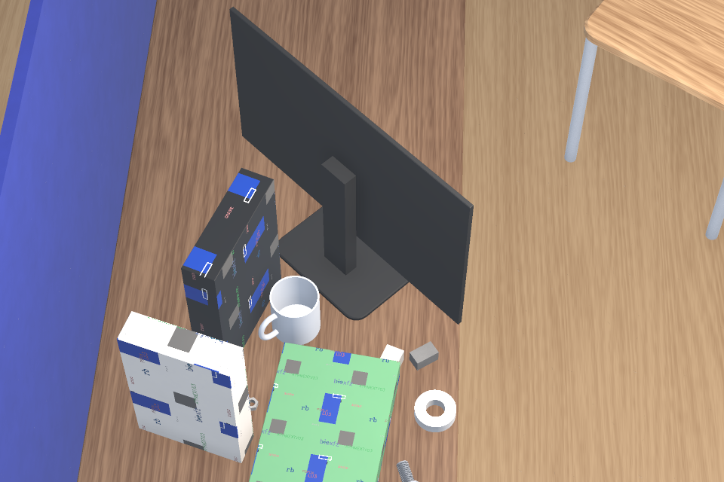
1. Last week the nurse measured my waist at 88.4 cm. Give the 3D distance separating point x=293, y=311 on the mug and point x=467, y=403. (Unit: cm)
78
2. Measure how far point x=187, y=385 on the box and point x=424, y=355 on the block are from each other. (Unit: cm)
45
